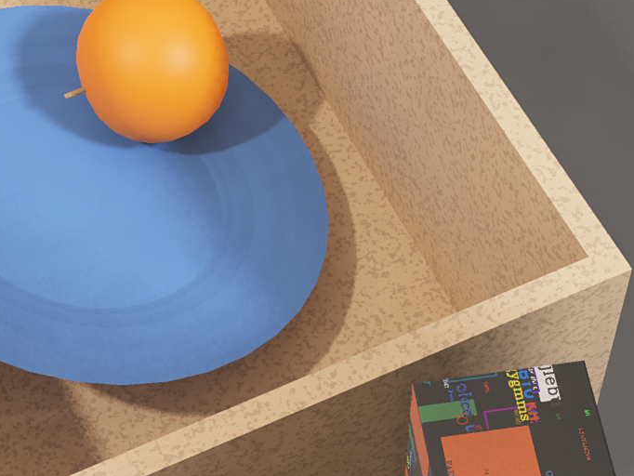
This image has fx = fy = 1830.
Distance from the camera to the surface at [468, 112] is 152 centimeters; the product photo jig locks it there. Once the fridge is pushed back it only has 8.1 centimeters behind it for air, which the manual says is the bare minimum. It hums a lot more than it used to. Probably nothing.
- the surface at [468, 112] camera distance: 152 centimeters
